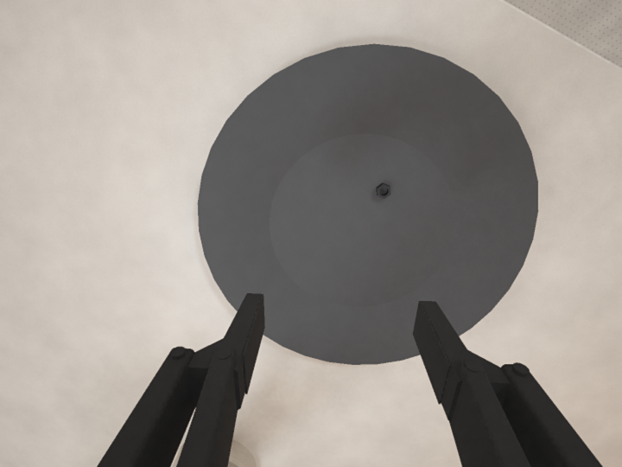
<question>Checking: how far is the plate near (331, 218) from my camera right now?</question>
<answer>24.4cm.</answer>
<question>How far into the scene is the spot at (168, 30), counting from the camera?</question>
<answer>20.8cm.</answer>
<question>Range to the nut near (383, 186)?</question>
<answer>22.7cm.</answer>
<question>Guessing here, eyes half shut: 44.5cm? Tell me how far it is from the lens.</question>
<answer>22.7cm.</answer>
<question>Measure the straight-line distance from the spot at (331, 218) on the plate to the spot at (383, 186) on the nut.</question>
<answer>4.5cm.</answer>
